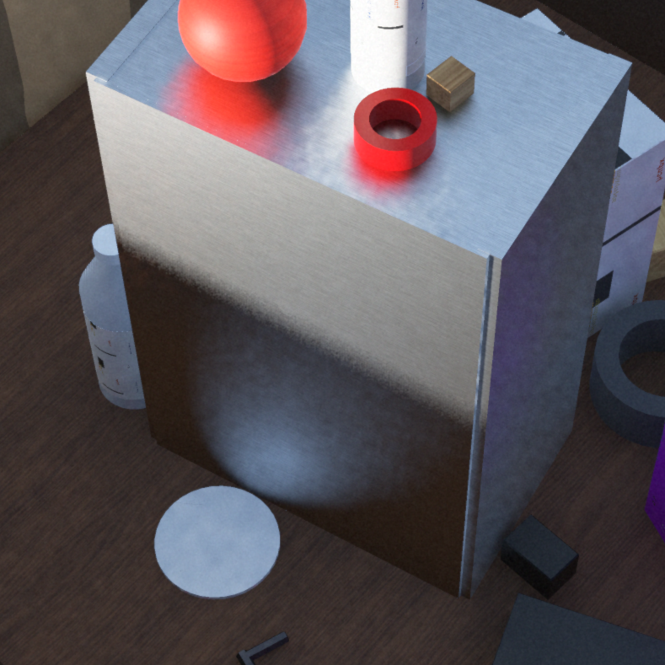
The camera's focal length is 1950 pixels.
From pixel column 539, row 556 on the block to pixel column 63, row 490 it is 38.8cm.
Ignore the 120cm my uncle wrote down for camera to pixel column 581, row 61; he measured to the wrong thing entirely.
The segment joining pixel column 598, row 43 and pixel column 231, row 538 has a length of 62.4cm.
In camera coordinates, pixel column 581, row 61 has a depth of 123.3cm.
